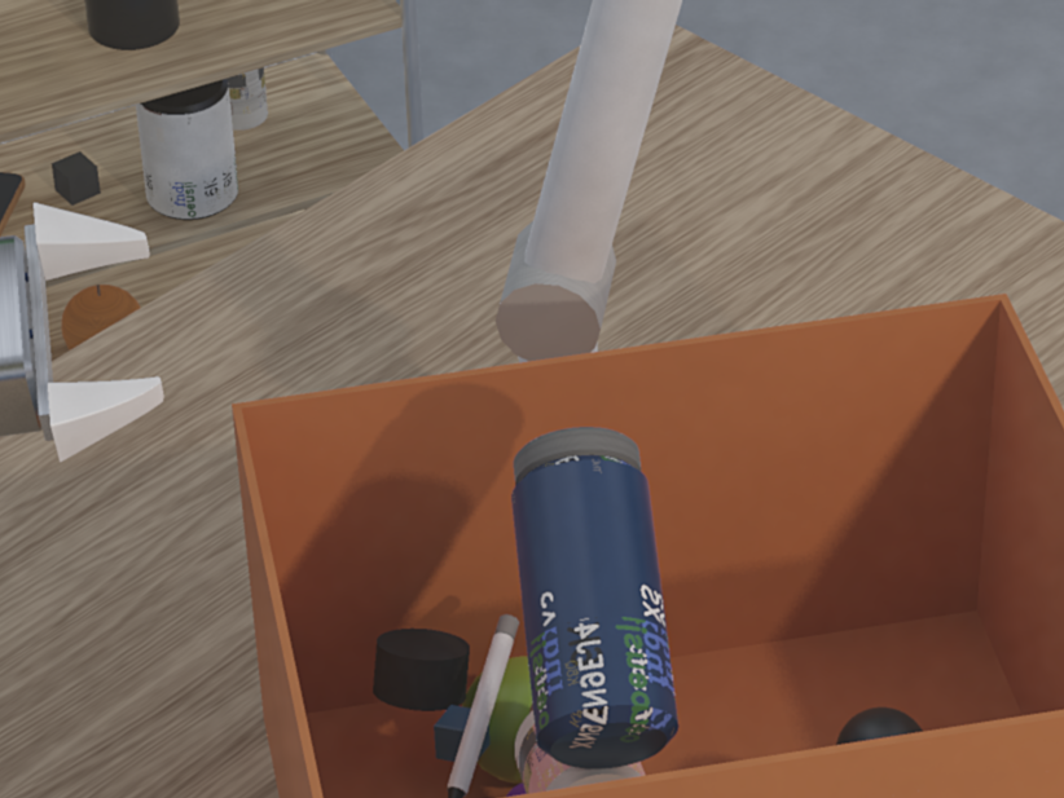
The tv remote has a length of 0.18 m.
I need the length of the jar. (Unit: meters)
It's 0.16 m long.
